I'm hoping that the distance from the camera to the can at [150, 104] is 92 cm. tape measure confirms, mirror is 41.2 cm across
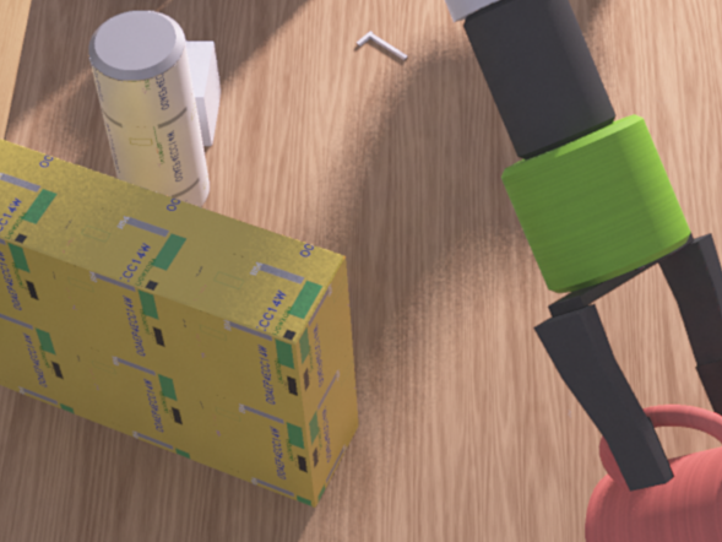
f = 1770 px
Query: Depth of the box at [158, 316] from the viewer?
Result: 85.3 cm.
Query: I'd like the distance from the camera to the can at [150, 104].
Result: 97 cm.
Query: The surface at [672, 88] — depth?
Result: 110.8 cm.
